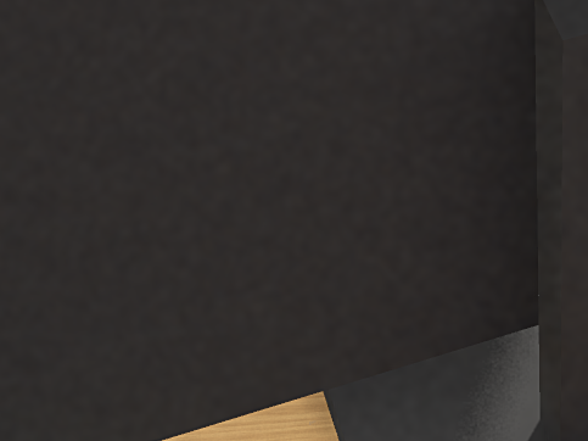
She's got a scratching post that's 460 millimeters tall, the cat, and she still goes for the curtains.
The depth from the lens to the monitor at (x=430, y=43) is 565 millimeters.
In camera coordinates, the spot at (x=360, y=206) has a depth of 622 millimeters.
